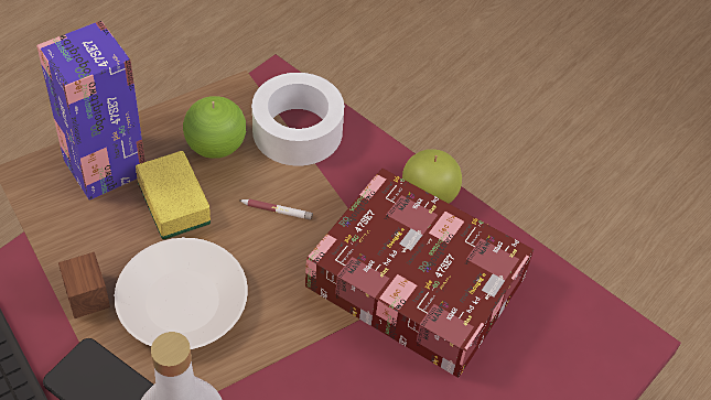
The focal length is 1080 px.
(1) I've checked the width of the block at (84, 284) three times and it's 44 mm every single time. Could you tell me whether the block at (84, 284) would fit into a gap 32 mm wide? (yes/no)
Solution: no
